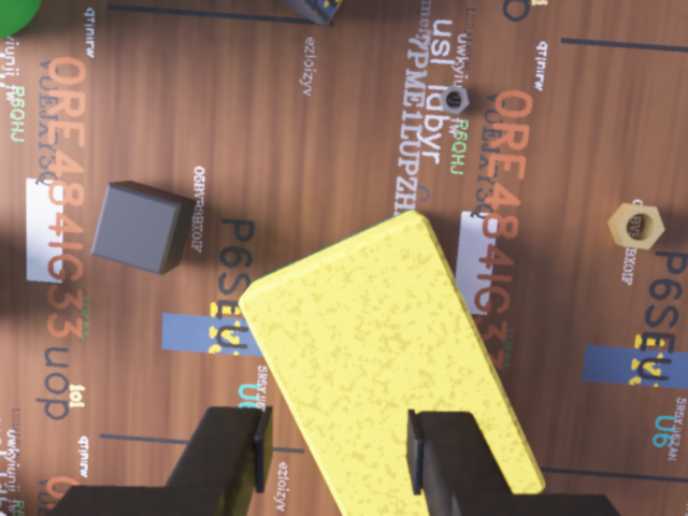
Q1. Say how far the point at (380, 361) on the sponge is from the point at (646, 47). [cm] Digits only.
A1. 15.3

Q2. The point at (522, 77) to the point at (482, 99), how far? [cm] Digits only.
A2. 1.7

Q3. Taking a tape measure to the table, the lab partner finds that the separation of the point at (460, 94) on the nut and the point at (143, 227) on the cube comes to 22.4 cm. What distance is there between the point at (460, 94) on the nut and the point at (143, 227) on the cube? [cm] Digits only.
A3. 22.4

